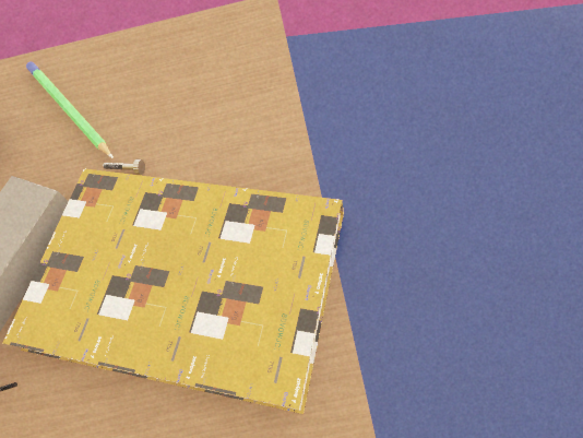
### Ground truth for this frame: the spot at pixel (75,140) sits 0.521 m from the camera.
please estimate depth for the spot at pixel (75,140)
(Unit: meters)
From what you told me, 0.521 m.

